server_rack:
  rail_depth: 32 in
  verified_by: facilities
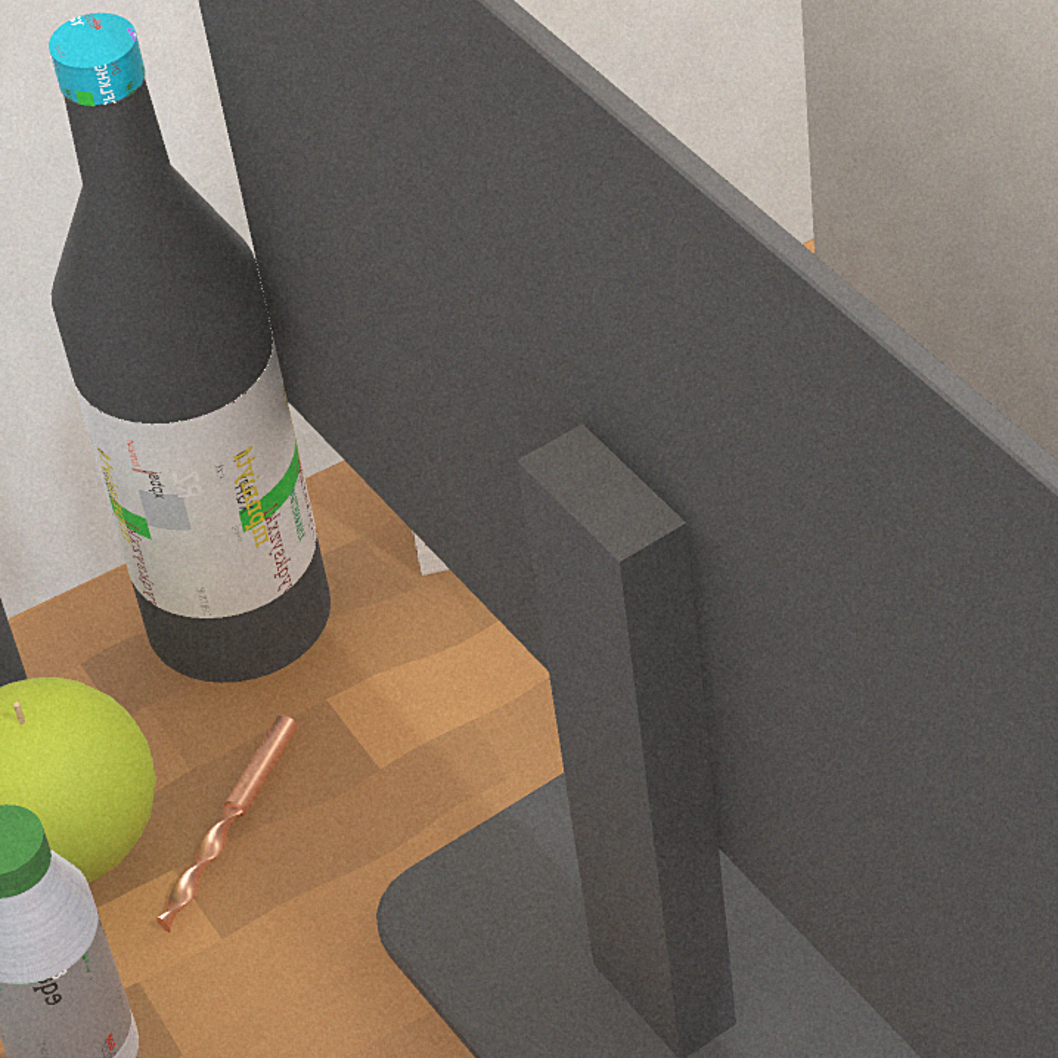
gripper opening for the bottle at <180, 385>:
3 in.
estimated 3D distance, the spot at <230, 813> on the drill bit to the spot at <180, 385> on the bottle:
7 in.
